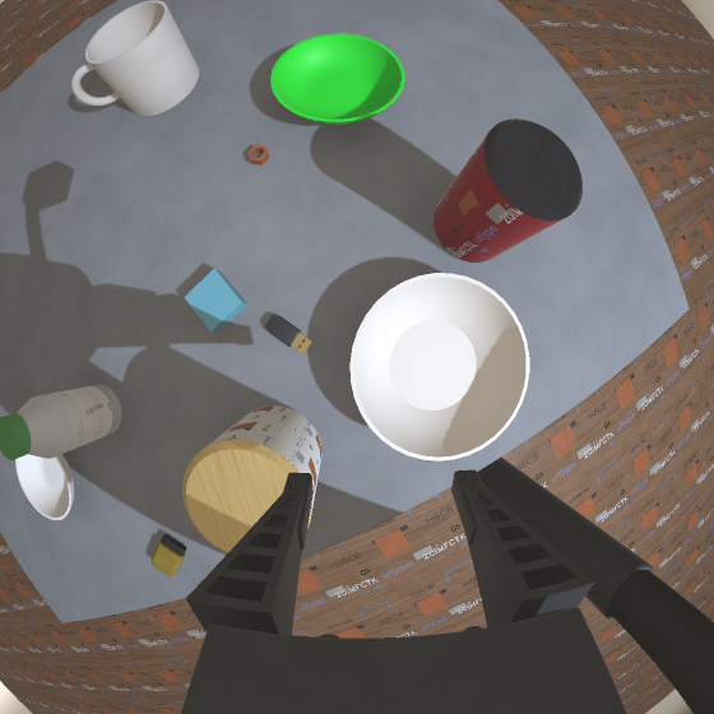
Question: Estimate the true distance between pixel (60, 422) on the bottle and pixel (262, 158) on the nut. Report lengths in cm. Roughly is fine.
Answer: 26 cm

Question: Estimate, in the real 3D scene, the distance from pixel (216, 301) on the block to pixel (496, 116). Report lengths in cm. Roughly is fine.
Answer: 31 cm

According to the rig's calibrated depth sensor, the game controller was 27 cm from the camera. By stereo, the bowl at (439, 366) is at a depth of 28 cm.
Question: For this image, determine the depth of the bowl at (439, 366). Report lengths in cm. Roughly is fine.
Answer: 28 cm

